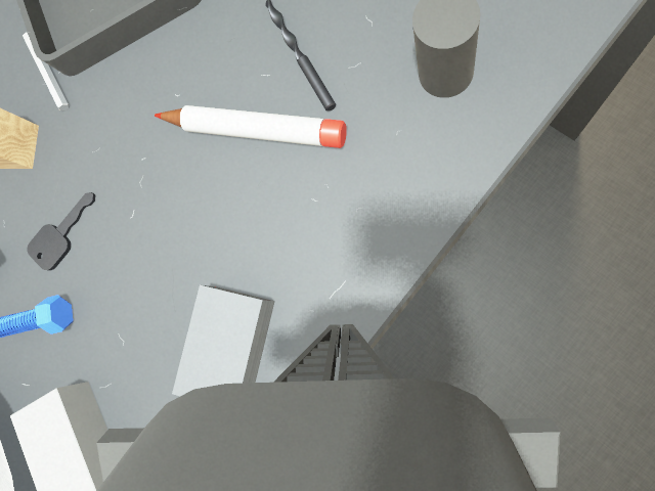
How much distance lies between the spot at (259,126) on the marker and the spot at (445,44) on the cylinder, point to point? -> ~4 inches
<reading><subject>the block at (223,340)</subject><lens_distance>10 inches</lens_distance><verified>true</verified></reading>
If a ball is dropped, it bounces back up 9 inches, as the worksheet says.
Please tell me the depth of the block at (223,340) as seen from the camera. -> 10 inches
